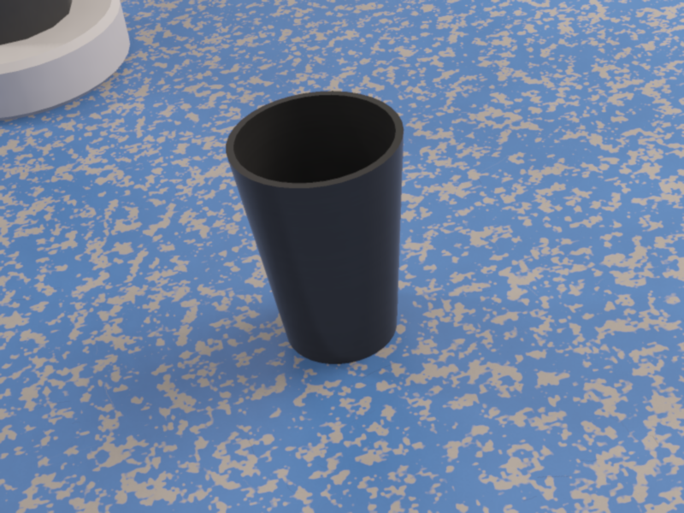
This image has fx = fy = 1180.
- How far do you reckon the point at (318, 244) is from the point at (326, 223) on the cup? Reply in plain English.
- I get 1.1 cm.
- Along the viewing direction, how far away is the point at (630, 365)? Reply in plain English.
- 46.8 cm.
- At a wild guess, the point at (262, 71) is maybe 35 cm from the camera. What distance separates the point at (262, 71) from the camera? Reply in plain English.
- It's about 69.1 cm away.
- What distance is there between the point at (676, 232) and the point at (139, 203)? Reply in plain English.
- ~26.1 cm
